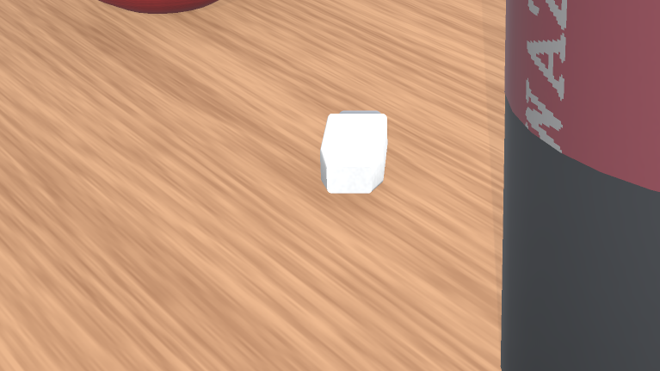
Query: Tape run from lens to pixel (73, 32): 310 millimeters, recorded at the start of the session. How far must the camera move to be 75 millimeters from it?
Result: 235 millimeters
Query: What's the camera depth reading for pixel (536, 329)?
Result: 161 millimeters
